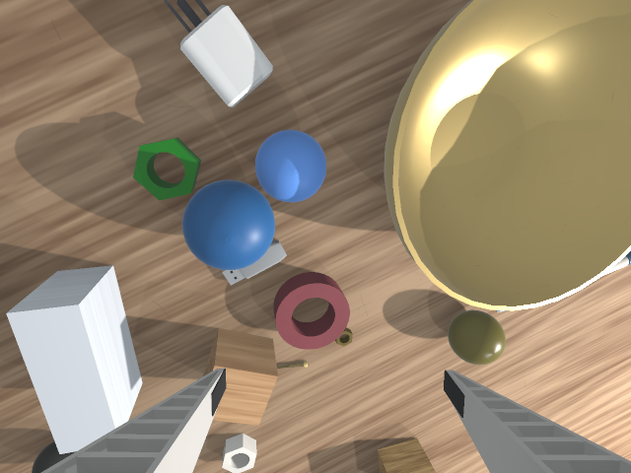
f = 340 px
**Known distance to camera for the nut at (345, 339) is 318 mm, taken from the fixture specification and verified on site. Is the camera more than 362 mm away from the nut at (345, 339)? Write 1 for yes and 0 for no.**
0

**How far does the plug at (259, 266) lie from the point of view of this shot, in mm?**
273

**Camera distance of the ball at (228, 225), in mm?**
205

